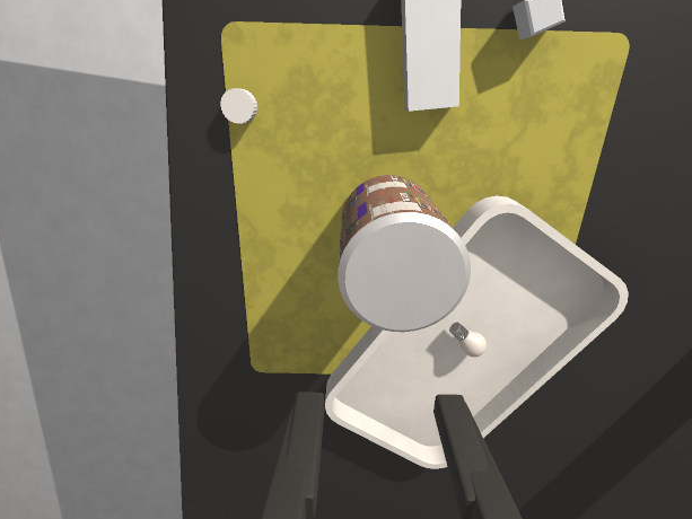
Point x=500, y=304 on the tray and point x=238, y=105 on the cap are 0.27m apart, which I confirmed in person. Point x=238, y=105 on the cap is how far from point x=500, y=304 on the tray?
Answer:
0.27m
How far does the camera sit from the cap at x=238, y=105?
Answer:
0.27m
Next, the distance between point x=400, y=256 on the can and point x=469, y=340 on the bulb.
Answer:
0.17m
